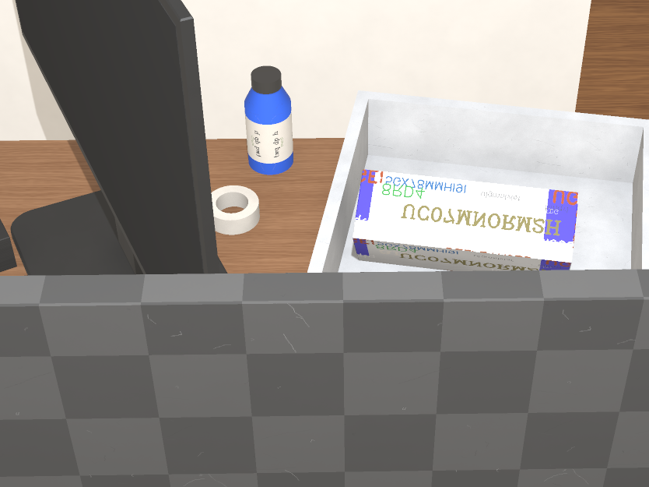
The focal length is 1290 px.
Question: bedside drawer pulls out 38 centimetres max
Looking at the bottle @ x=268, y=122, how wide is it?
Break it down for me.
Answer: Depth: about 129.7 cm
Opposite edges: (245, 121), (291, 119)
Size in the image = sqrt((291 - 245)^2 + (121 - 119)^2) = 46 px
Actual size = depth * size in the image / focal length = 129.7 * 46 / 1290 = 4.6 cm
